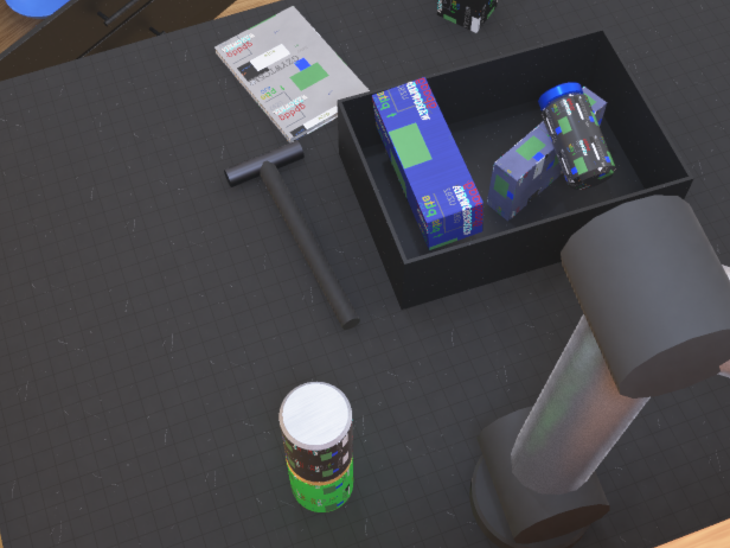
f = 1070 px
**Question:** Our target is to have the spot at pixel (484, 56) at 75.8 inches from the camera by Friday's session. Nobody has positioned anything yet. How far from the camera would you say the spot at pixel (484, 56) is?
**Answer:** Close to 62.5 inches.

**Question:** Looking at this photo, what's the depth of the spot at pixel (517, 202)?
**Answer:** Roughly 55.8 inches from the viewpoint.

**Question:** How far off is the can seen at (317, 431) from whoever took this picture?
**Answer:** I'd estimate 42.1 inches.

